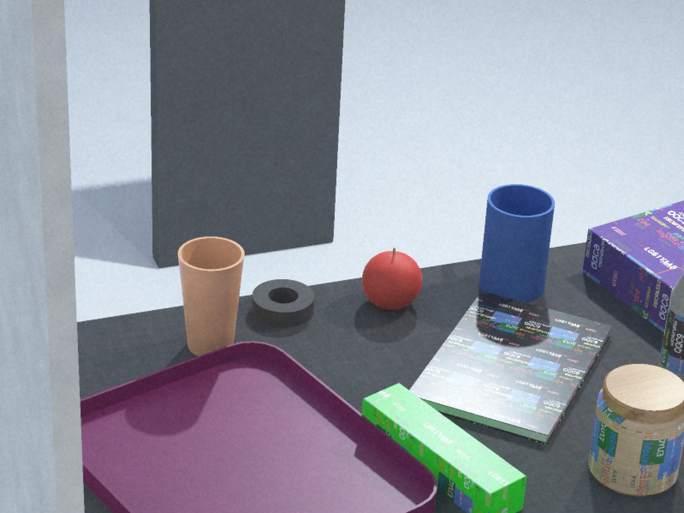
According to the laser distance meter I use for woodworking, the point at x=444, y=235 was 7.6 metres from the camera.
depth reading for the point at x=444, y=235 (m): 7.6
